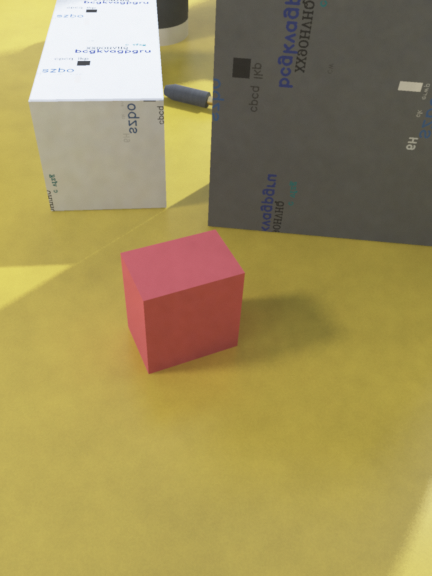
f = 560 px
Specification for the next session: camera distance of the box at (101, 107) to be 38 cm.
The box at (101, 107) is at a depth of 28.5 cm.
